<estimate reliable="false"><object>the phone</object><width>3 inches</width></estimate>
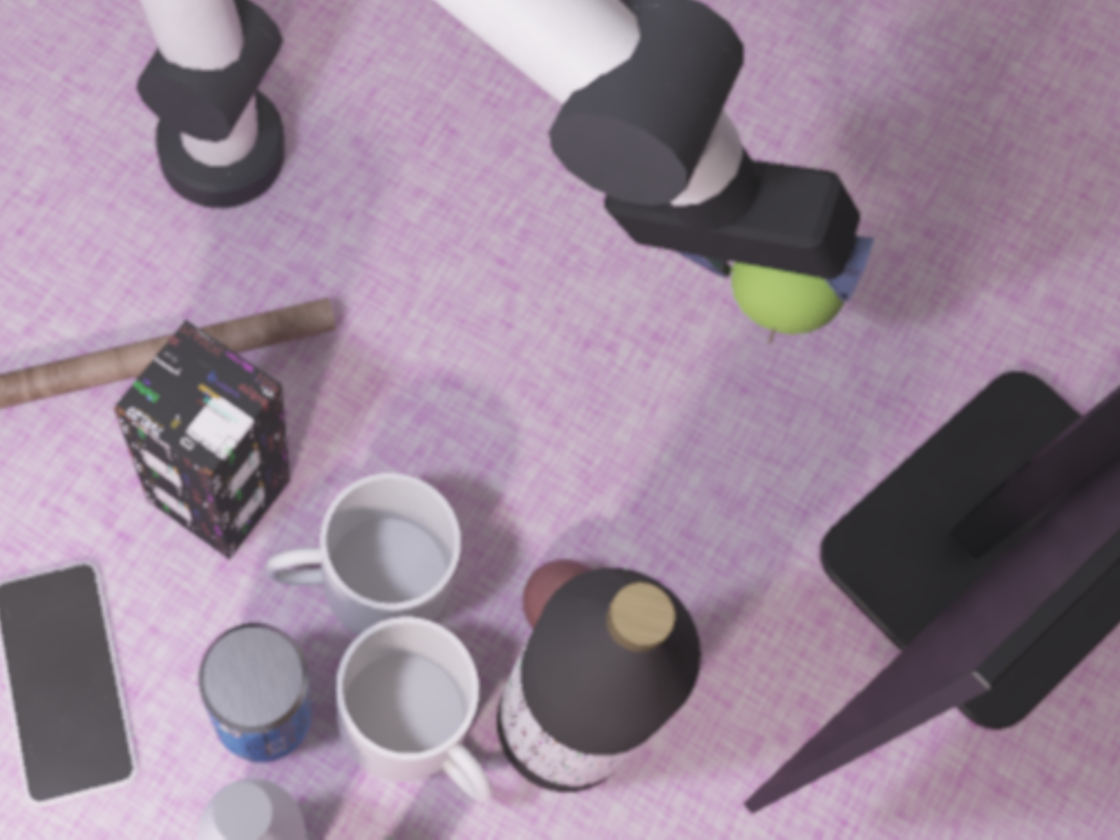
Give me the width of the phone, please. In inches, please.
2.8 inches.
